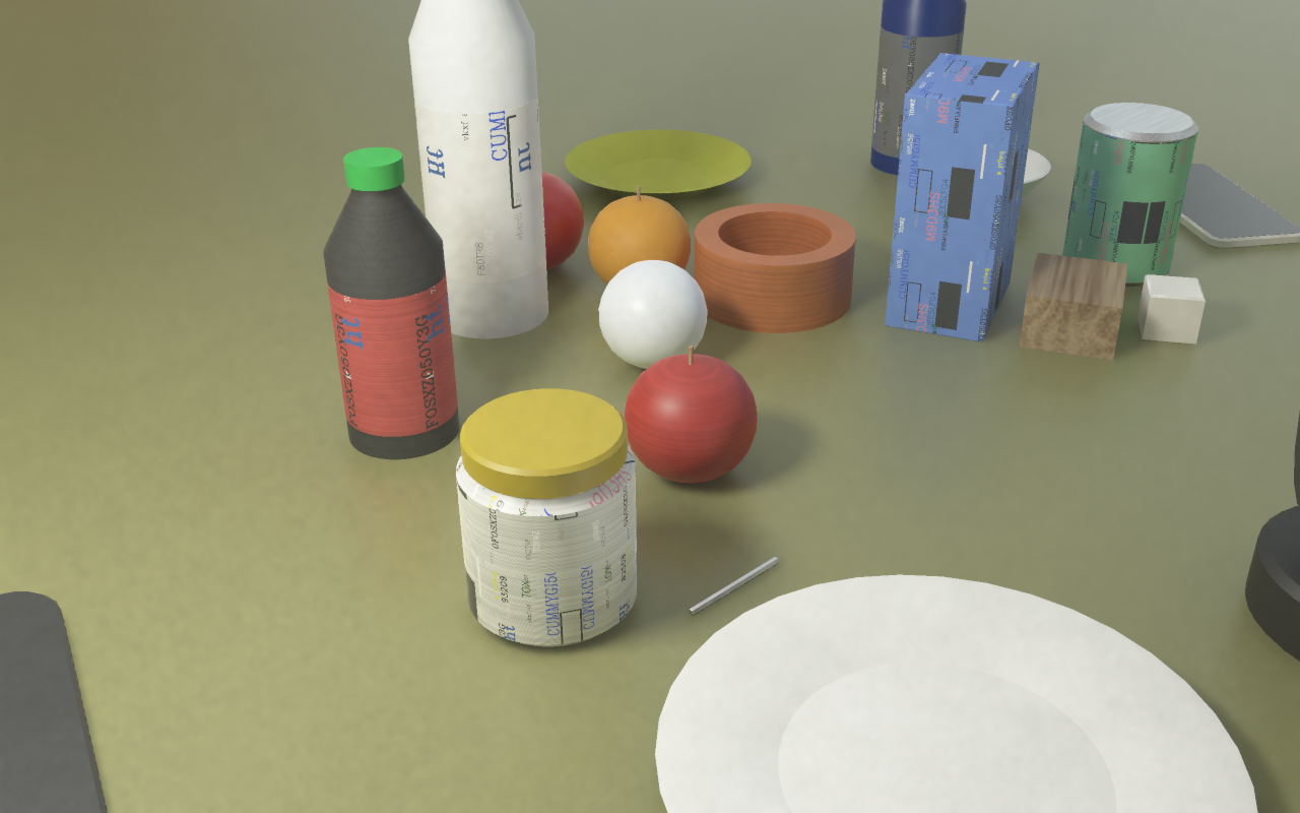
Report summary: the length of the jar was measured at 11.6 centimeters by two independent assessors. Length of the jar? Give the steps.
Real size = 11.6 cm (your figure)
There's nothing to calculate: the length is 11.6 cm.
